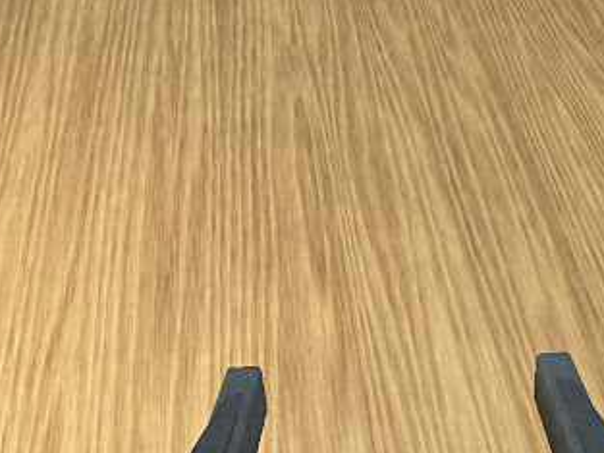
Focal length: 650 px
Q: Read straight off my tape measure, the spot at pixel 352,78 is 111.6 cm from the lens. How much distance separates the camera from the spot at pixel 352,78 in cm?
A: That's given as 111.6 cm.
